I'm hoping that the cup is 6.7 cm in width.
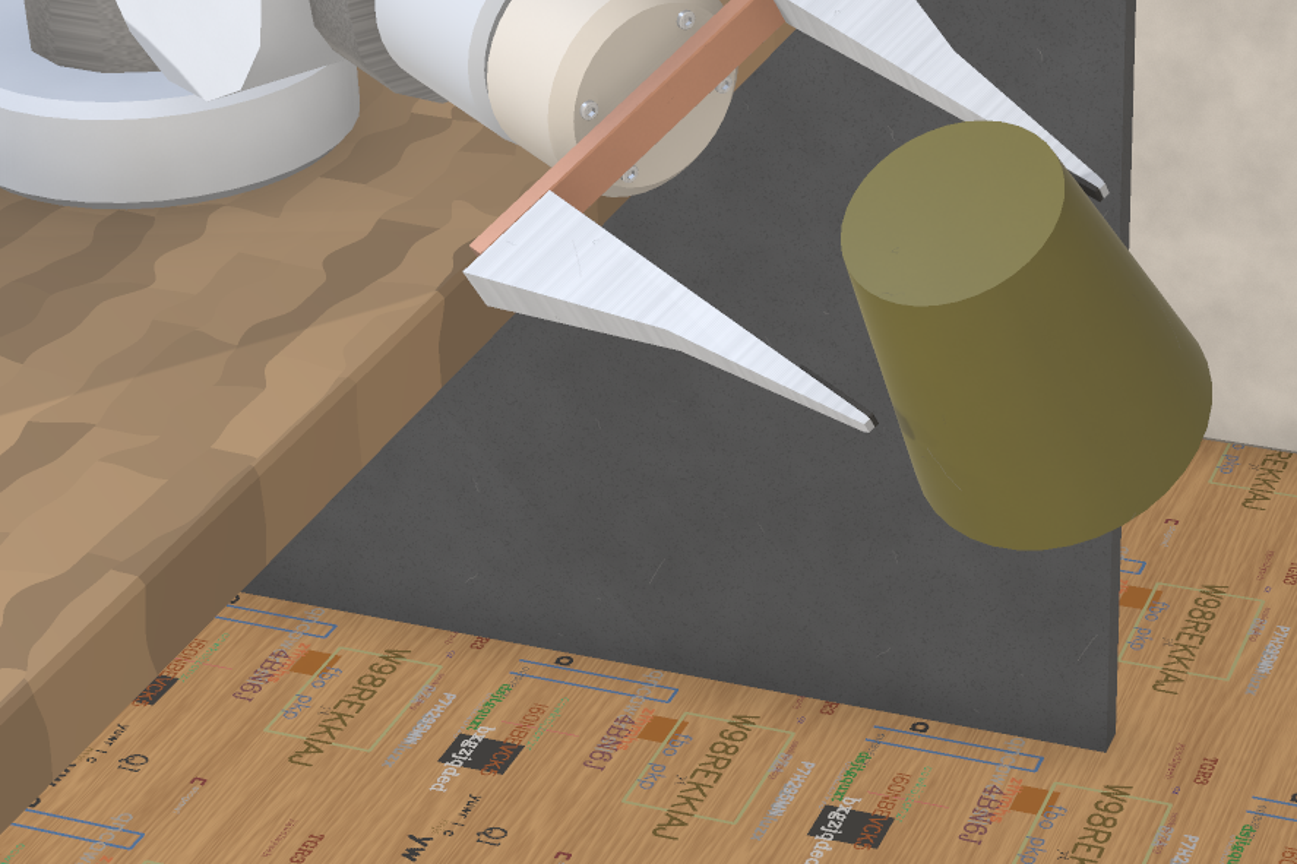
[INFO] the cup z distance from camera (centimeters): 69.3
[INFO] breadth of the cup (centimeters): 6.4
